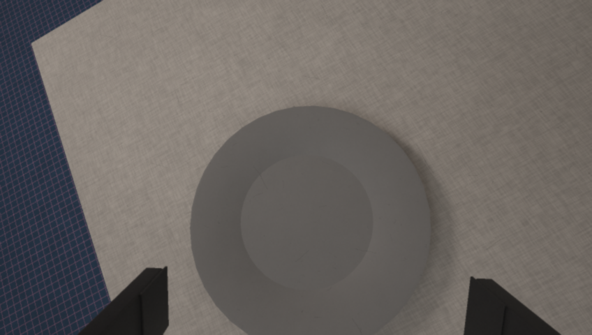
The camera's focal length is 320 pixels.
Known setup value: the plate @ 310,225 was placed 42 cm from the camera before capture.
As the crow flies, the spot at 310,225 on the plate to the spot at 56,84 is 50.8 cm.
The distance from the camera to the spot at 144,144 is 49.7 cm.
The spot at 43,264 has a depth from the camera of 152.9 cm.
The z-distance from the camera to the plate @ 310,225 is 42 cm.
